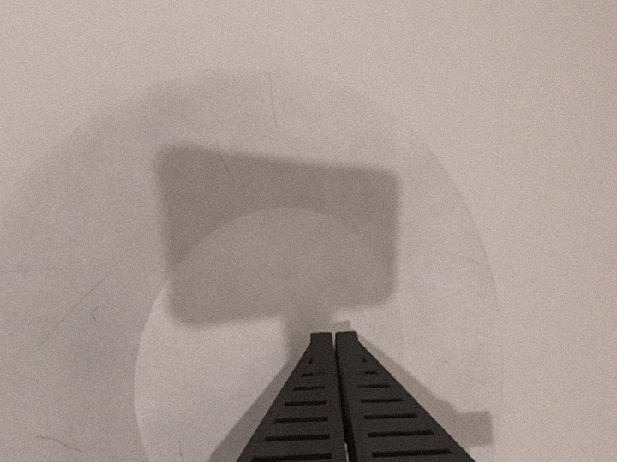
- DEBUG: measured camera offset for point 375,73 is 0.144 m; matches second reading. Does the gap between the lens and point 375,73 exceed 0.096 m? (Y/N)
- Y
